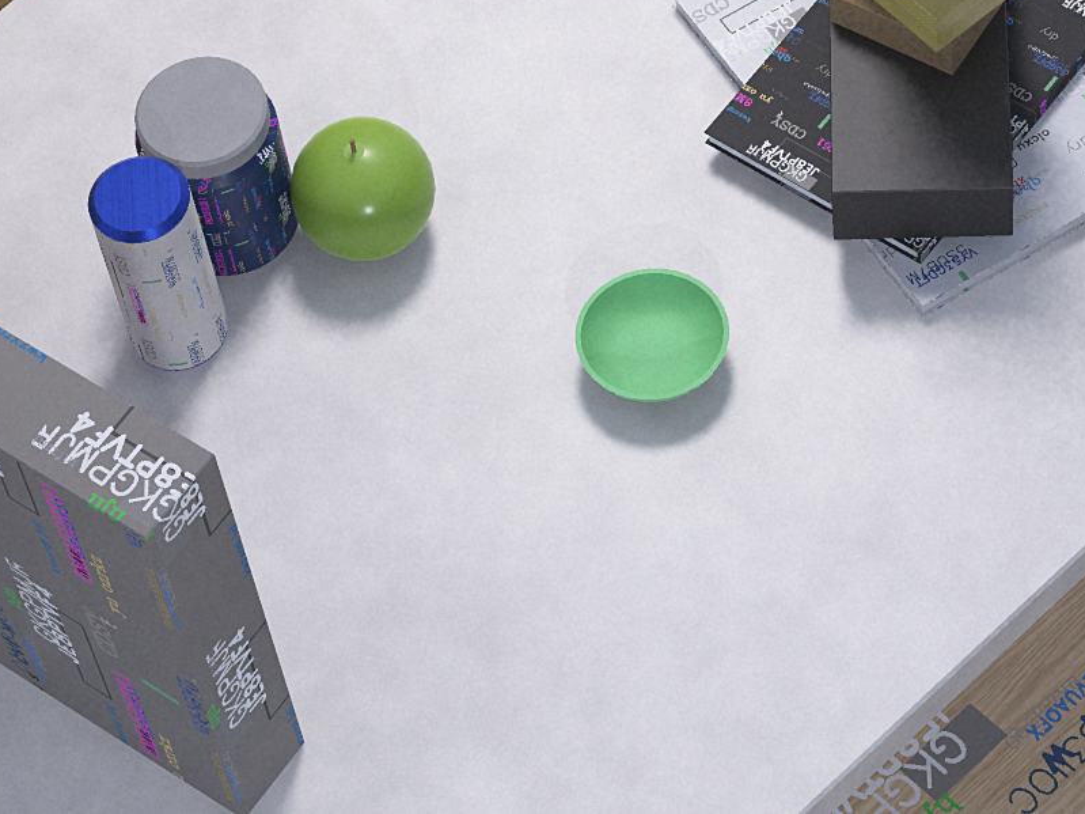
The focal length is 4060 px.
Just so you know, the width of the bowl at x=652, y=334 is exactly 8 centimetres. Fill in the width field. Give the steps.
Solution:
Actual size = 8.0 cm (given)
No estimate is needed, so the answer is 8.0 cm.
